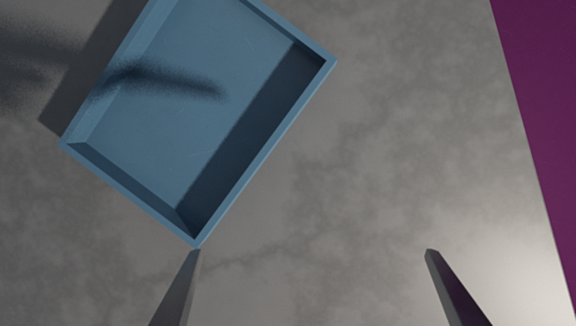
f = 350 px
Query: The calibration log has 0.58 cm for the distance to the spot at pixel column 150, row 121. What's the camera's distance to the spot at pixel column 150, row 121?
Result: It looks closer to 25.2 cm, so I'd double-check that 0.58 cm.
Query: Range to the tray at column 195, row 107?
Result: approximately 24.8 cm
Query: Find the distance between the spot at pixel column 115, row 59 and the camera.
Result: approximately 22.8 cm
